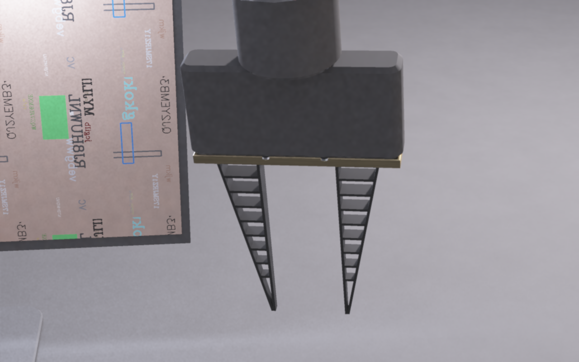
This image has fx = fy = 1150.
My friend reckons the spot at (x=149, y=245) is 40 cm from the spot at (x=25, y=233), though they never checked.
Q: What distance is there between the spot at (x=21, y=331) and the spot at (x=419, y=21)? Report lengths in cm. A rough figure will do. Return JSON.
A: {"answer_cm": 134}
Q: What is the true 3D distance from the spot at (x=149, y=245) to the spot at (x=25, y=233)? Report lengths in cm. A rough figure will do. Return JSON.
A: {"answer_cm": 31}
